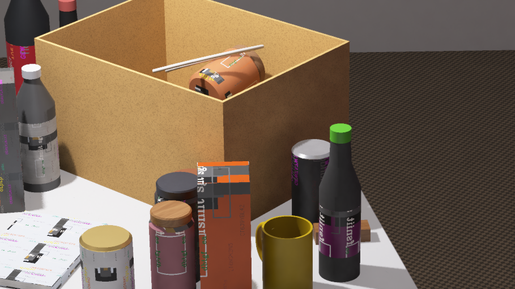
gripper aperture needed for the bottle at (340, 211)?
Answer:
0.06 m
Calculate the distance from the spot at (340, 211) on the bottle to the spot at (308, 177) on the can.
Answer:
0.17 m
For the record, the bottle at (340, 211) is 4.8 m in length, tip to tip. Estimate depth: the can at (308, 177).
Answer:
2.67 m
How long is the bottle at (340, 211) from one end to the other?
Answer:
Roughly 0.24 m. The 4.8 m figure must have the wrong number or unit.
